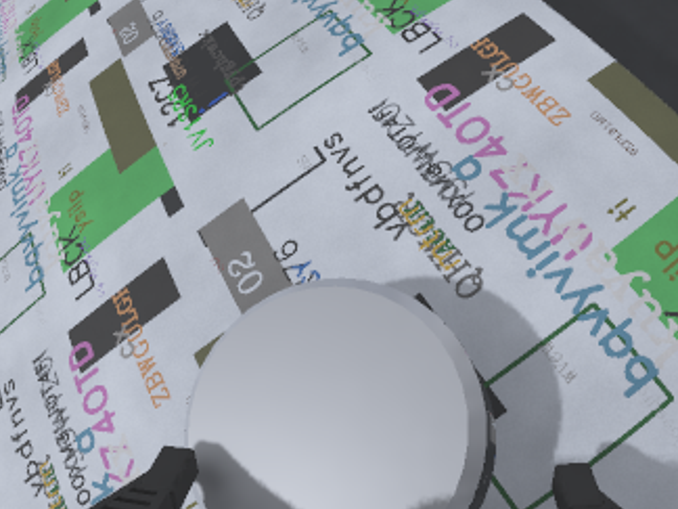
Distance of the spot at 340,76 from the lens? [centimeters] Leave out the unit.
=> 24.4
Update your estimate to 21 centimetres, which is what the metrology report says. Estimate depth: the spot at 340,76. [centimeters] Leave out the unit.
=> 21
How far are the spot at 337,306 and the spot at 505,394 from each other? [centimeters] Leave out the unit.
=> 4.9
